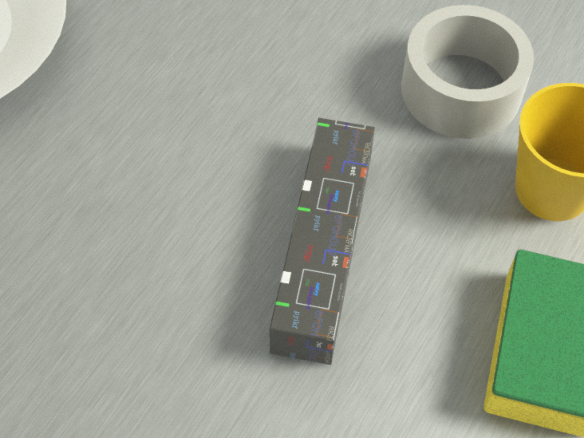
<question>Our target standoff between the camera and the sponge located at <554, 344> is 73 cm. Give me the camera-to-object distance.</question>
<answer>65.7 cm</answer>
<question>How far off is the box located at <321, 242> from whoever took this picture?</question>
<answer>69.2 cm</answer>
